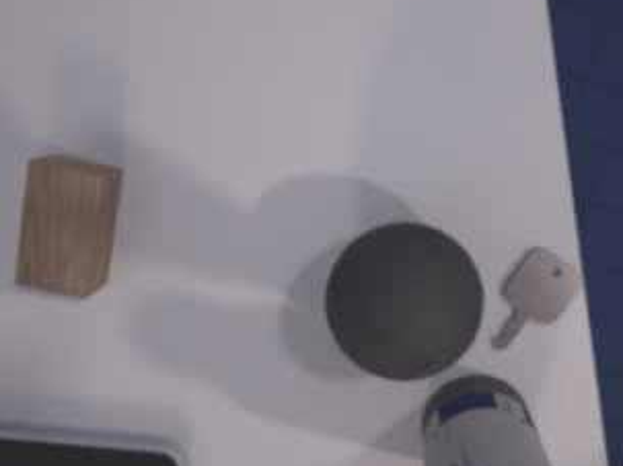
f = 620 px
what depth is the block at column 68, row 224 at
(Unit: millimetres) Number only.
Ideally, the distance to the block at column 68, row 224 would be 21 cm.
238
